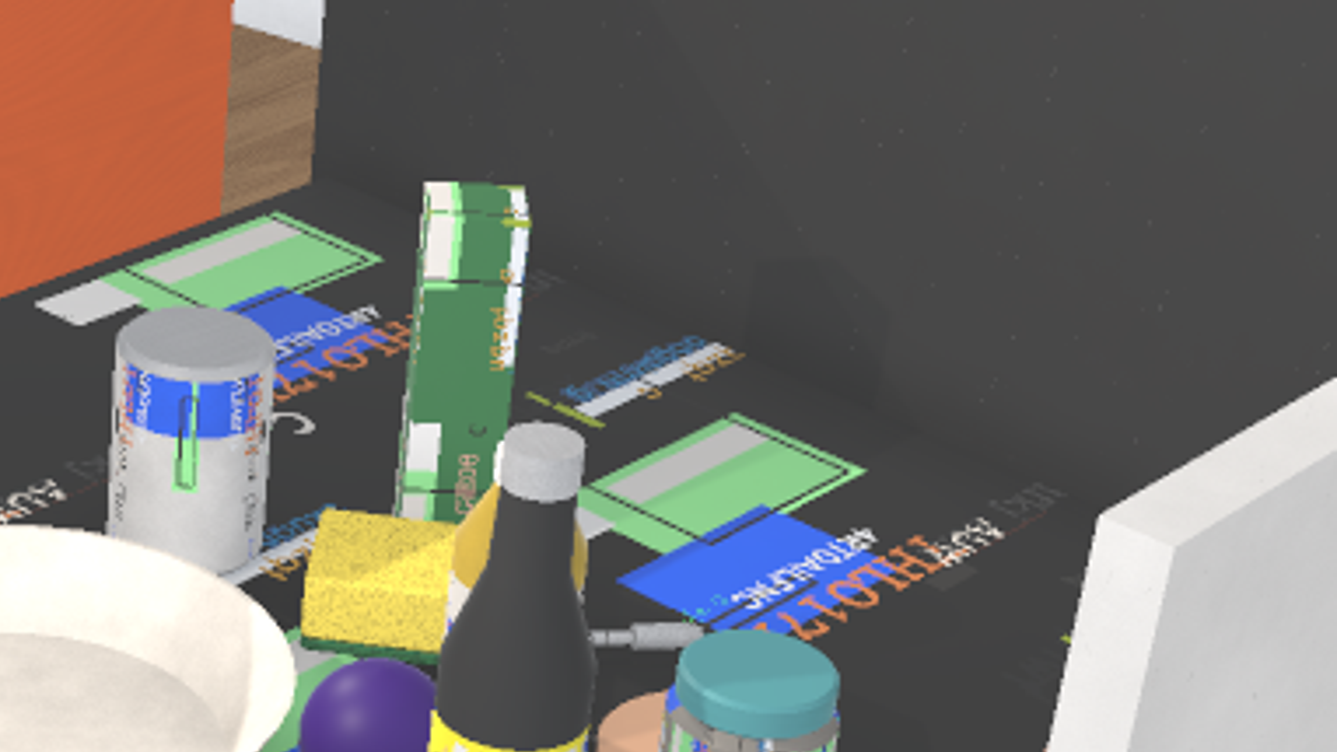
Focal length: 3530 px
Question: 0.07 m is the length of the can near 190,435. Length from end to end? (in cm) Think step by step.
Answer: Physical size = 7.0 cm (given)
So the length is 7.0 cm.
